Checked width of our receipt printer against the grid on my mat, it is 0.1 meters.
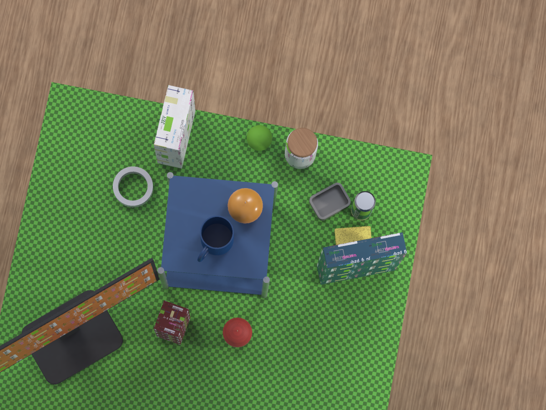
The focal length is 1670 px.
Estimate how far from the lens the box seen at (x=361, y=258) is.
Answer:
4.01 meters
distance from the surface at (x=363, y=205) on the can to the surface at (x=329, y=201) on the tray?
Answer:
0.16 meters
